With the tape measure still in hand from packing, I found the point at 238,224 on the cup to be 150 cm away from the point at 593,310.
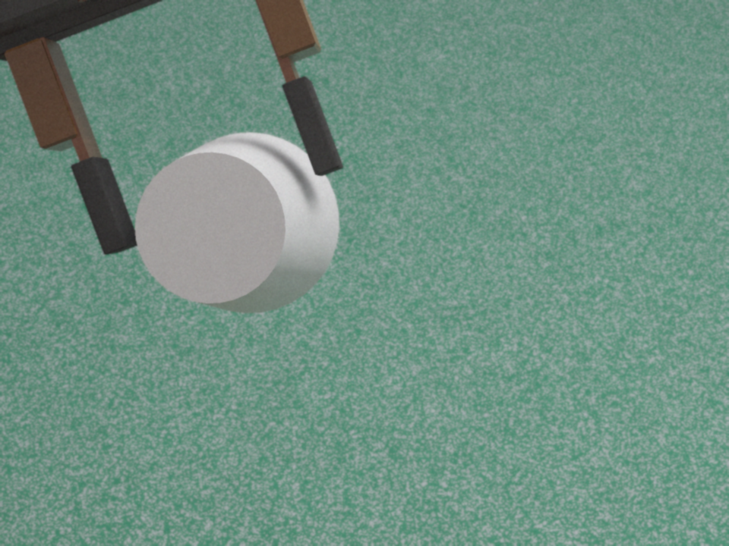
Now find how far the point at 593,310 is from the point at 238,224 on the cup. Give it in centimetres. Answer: 150 cm
